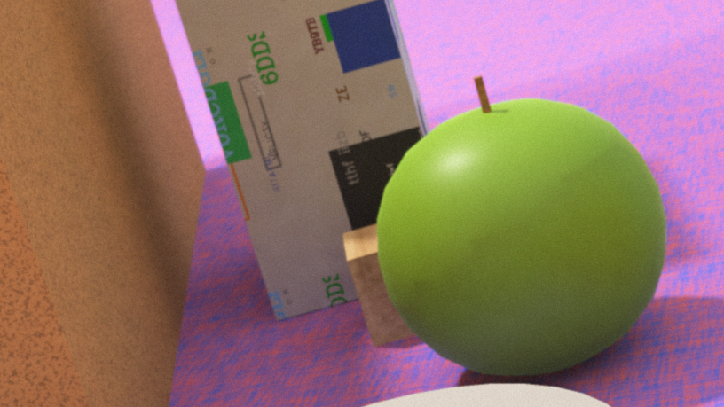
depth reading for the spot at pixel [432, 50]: 38 inches.
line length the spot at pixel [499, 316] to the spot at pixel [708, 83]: 12 inches.
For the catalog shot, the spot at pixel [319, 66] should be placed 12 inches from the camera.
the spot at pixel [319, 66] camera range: 23 inches.
